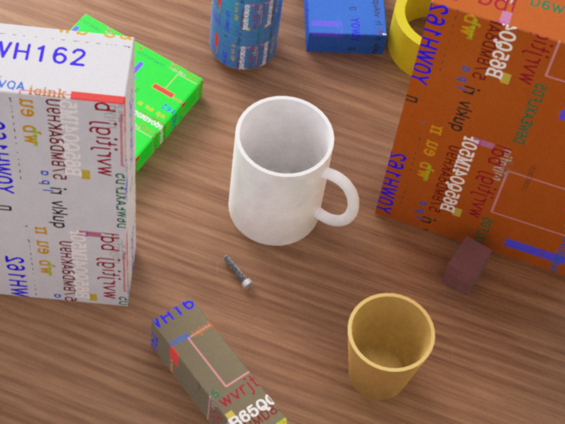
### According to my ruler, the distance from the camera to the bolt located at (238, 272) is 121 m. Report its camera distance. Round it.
About 121 cm, going by the photo. Is 121 m a typo?

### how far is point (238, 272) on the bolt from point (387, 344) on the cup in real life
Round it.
~14 cm.

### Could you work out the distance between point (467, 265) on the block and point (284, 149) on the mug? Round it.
~19 cm.

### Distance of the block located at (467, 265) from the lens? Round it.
~121 cm.

